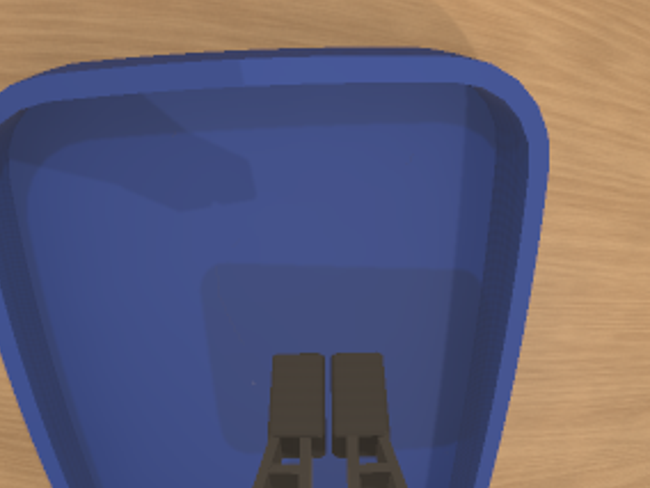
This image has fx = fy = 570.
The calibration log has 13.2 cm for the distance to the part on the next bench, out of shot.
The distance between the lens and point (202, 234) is 11.7 cm.
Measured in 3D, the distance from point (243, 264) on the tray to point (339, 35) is 5.2 cm.
